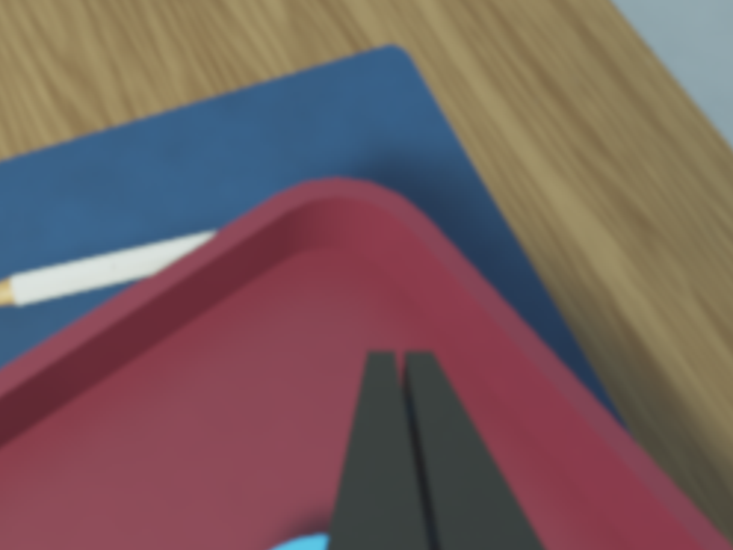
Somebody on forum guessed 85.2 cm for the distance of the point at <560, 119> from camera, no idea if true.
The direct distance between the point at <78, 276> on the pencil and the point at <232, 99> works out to 10.3 cm.
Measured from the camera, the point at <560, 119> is 40.1 cm away.
